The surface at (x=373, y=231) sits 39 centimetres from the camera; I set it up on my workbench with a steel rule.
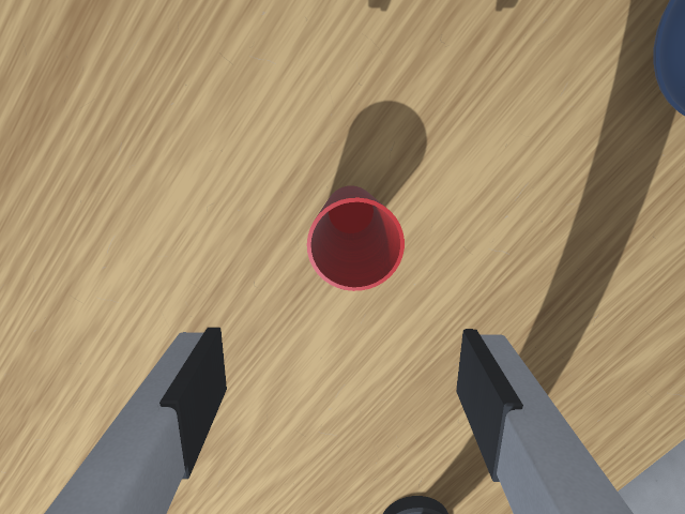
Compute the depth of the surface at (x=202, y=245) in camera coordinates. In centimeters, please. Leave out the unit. 42.1
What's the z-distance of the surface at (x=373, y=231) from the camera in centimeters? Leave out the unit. 39
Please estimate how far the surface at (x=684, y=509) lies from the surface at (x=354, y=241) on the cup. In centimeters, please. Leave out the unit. 49.7
